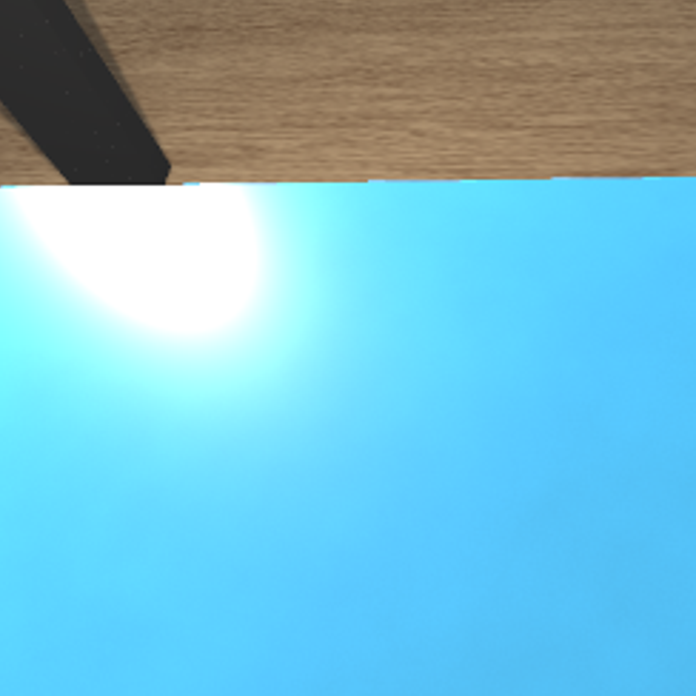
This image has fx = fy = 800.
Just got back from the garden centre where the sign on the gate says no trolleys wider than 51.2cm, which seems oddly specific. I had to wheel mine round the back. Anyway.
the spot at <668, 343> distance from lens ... 19.5cm
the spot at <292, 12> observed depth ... 175.4cm
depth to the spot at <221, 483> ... 21cm
